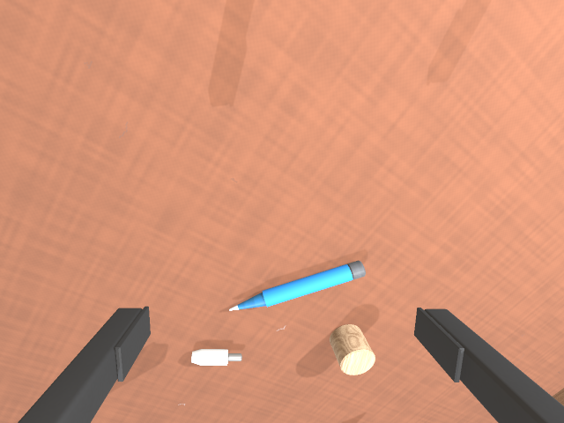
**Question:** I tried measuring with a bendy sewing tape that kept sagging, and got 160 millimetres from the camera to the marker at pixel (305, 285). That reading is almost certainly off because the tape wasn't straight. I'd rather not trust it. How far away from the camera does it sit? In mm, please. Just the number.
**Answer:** 208

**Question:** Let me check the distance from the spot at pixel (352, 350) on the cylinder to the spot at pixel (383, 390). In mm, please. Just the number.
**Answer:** 106

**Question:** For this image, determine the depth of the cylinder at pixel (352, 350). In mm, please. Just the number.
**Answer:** 224

